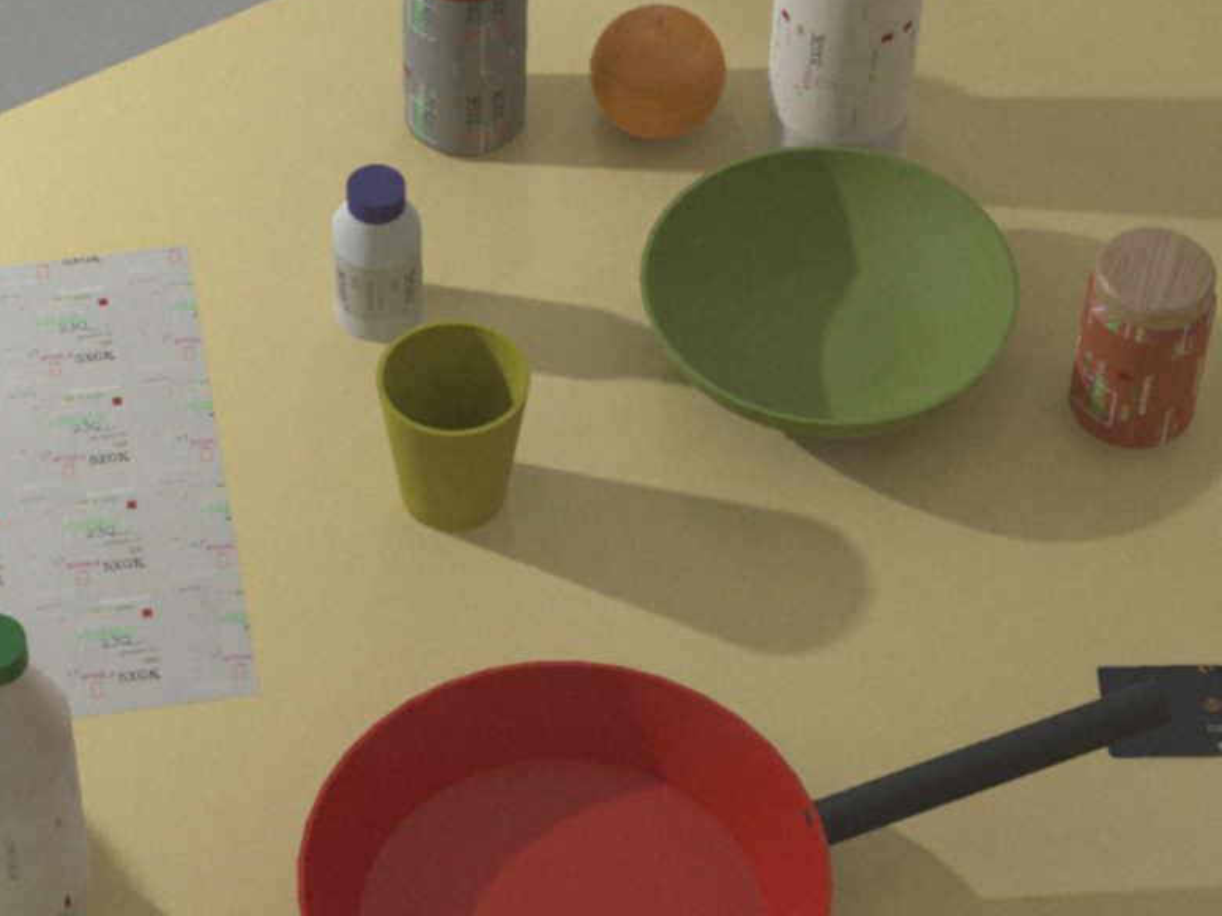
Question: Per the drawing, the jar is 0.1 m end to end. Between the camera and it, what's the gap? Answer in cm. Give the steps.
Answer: Real size: about 10.0 cm (from the question)
Endpoints: (1121, 446), (1165, 228)
Size in the image = sqrt((1165 - 1121)^2 + (446 - 228)^2) = 222 px
Focal length: about 4030 px
Depth = focal length * real size / size in the image = 4030 * 10.0 / 222 = 181.5 cm
